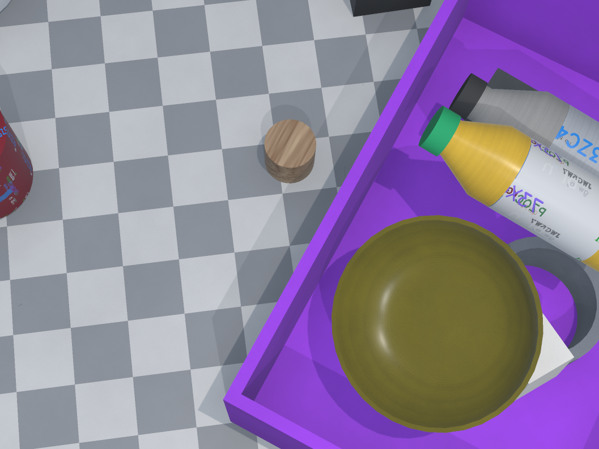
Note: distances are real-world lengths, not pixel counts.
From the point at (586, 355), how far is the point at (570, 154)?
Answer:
Approximately 0.162 meters
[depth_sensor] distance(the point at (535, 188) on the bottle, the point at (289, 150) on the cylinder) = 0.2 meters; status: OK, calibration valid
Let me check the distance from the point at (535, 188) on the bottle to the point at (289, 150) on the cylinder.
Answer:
0.2 meters
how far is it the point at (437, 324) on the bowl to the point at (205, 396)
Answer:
Approximately 0.184 meters
